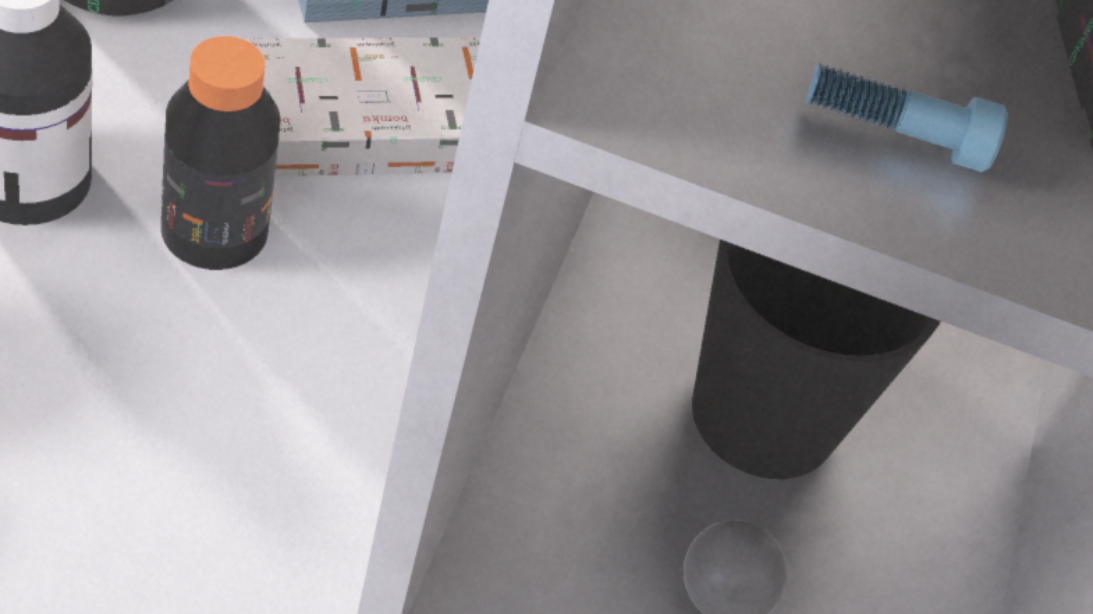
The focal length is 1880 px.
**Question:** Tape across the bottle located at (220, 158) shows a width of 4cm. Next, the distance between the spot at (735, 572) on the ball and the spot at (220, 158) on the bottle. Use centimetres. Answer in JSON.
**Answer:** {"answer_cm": 23.2}

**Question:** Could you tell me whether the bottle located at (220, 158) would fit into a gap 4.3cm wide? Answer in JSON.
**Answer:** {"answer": true}

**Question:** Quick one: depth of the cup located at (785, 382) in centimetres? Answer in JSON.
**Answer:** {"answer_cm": 62.9}

